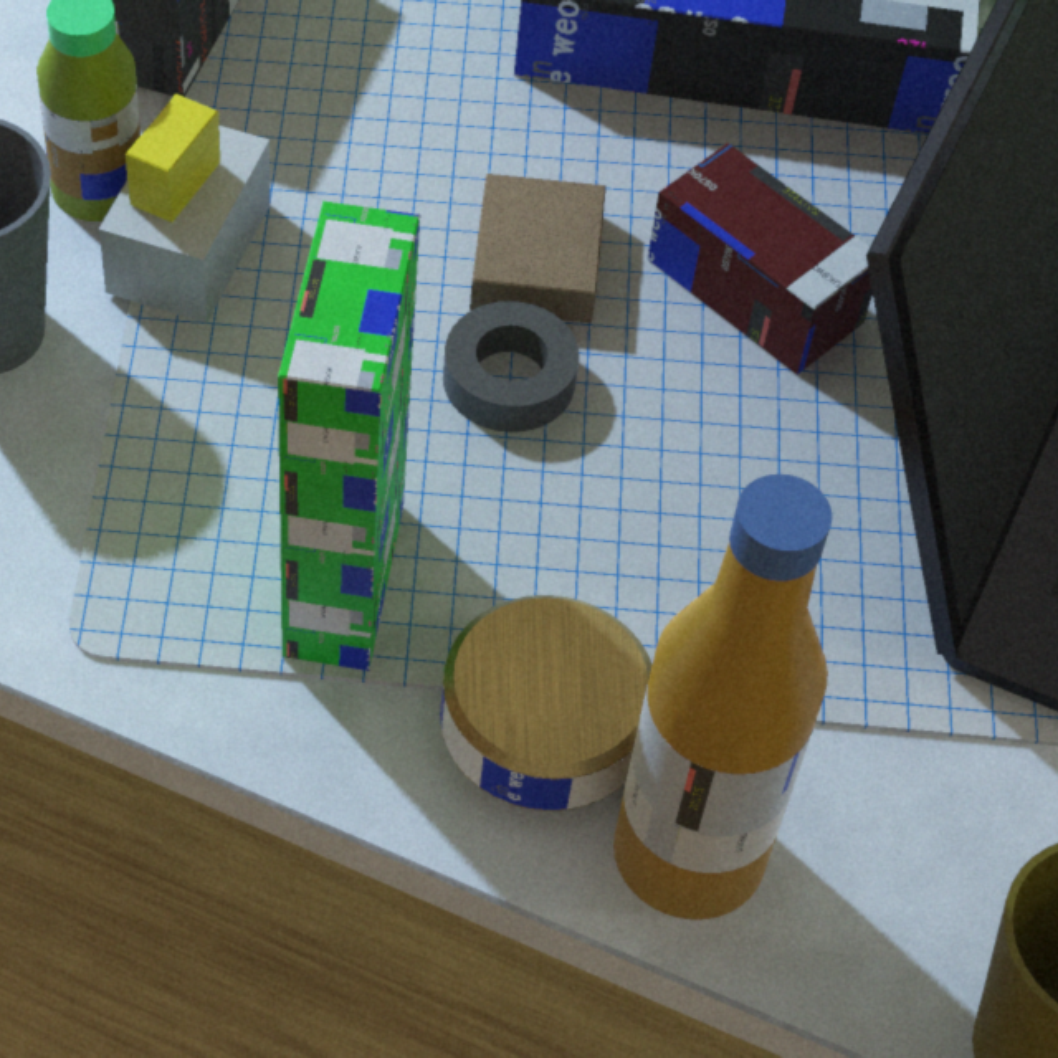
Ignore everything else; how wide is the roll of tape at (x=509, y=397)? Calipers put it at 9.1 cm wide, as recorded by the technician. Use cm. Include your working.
Real span ~ 9.1 cm, as given
Answer: 9.1 cm
